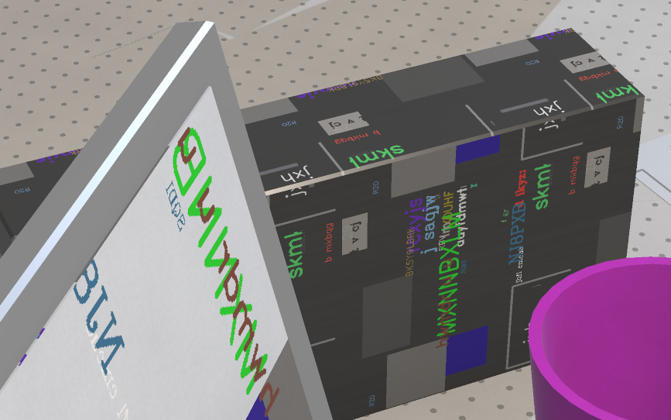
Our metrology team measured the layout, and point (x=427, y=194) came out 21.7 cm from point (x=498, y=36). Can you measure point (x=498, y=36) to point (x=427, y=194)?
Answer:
21.7 cm.
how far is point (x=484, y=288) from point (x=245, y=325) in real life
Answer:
19.4 cm.
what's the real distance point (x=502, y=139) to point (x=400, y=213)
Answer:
3.3 cm.
